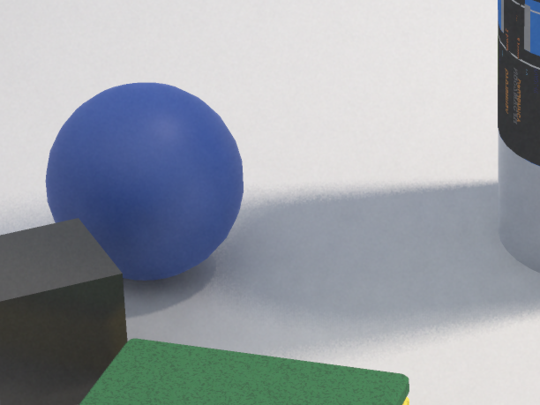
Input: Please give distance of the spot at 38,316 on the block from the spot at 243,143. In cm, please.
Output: In the real scene, the spot at 38,316 on the block and the spot at 243,143 are separated by 20.3 centimetres, point to point.
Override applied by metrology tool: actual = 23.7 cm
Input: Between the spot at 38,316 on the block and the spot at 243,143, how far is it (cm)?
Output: Going straight from the spot at 38,316 on the block to the spot at 243,143 covers 23.7 centimetres.
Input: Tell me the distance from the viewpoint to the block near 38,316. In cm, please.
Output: The camera is separated from the block near 38,316 by 88.1 centimetres.
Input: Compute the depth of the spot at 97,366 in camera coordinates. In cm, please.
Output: Seen from the camera, the spot at 97,366 lies at a depth of 89.9 centimetres.
